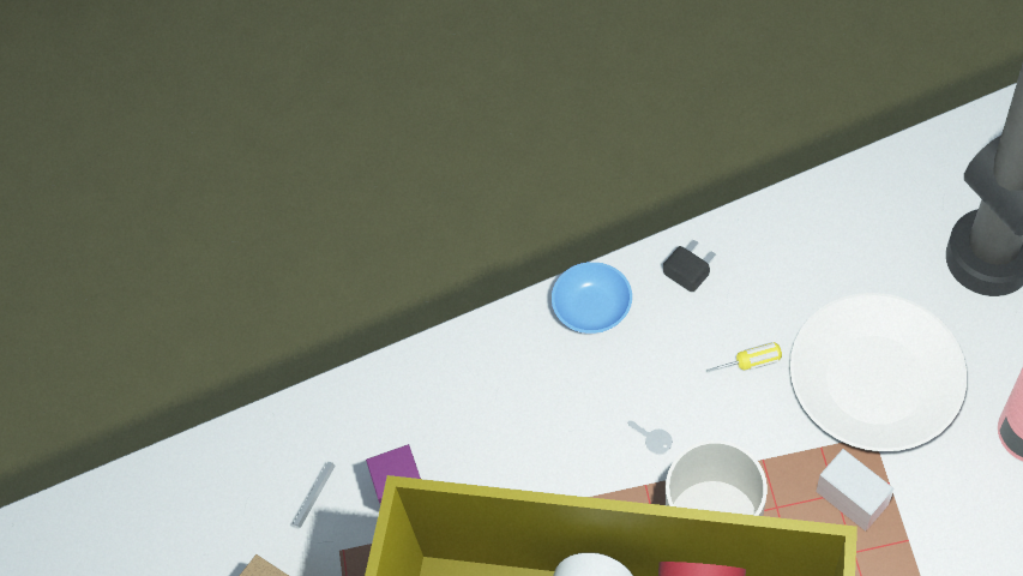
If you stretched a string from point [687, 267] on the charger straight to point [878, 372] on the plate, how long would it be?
0.21 m

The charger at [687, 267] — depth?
1.48 m

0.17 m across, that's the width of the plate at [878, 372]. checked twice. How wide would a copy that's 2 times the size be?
0.34 m

